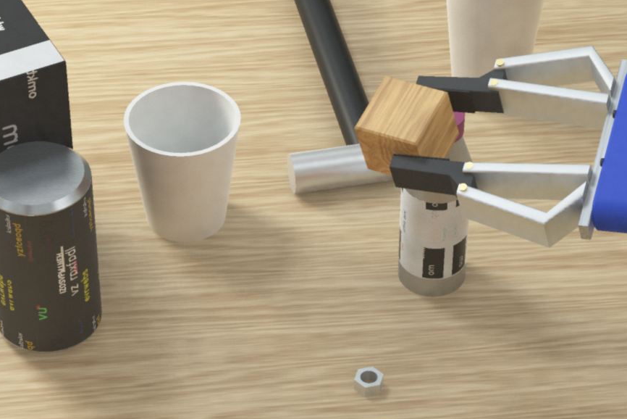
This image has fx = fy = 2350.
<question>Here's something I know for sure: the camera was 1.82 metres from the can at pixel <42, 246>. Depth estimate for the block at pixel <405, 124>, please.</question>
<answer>1.74 metres</answer>
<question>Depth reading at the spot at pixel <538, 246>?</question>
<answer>2 metres</answer>
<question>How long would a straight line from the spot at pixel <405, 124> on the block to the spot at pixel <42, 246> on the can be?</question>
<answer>0.3 metres</answer>
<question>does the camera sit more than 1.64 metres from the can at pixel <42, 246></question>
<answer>yep</answer>
